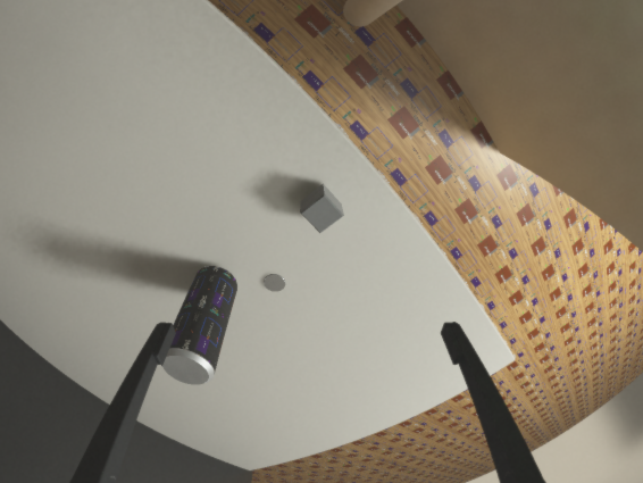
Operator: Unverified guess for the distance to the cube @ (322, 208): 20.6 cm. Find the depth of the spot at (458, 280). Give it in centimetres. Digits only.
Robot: 37.7
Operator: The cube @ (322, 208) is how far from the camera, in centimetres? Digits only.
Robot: 28.8
